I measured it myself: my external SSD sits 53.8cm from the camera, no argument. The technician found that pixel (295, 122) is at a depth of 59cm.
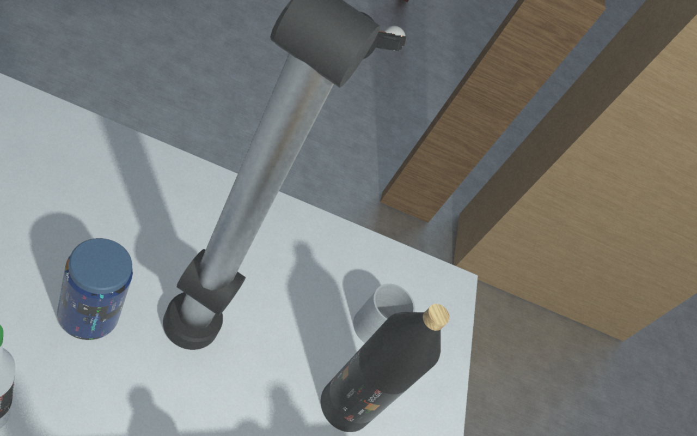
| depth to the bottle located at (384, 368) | 79.8cm |
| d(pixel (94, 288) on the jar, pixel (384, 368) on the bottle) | 32.3cm |
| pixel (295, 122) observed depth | 59cm |
